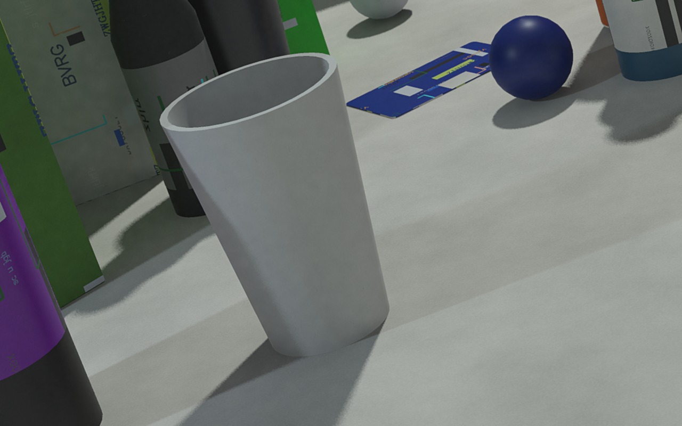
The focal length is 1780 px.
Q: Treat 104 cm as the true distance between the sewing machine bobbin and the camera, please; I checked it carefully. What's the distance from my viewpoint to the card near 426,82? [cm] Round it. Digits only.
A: 94
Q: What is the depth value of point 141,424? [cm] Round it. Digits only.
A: 67
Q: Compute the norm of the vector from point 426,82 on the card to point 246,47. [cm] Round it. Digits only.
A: 11
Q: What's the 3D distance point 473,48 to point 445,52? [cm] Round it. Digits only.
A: 2
